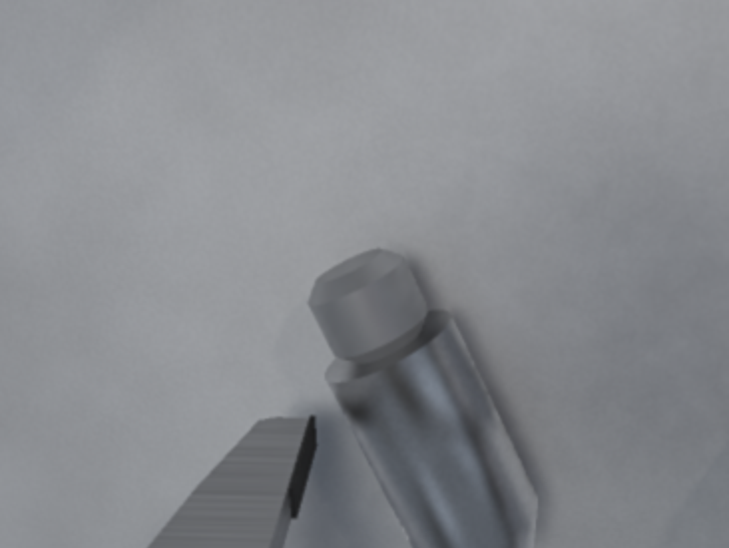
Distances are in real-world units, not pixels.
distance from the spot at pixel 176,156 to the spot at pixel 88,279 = 3 cm
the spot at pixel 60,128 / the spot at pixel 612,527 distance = 11.7 cm
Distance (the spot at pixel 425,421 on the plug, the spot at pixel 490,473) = 1.4 cm
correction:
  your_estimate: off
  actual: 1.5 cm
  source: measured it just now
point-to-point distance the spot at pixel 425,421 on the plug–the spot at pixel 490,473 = 1.5 cm
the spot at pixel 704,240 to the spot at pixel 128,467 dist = 12.4 cm
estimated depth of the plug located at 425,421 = 13.6 cm
